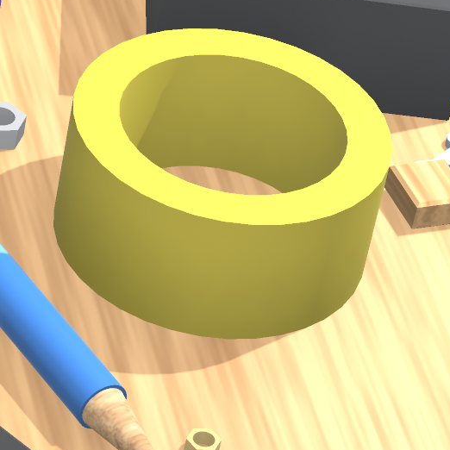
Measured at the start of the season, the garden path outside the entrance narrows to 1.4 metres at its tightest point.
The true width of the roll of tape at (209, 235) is 0.1 metres.
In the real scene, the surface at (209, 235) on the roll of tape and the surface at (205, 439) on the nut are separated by 0.07 metres, point to point.
